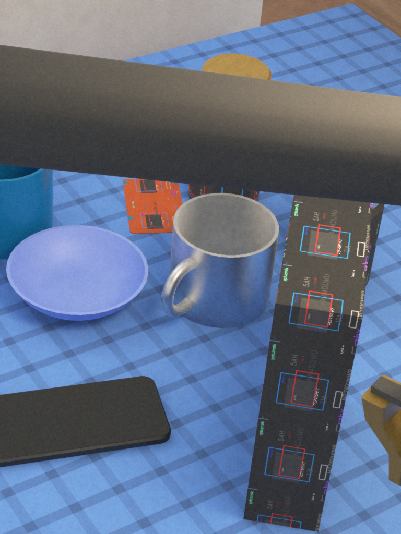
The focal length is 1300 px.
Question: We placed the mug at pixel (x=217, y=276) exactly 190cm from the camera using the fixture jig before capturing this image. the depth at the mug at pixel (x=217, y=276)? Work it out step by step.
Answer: Distance from the camera = 190.0 cm (your figure)
No estimate is needed, so the answer is 190.0 cm.
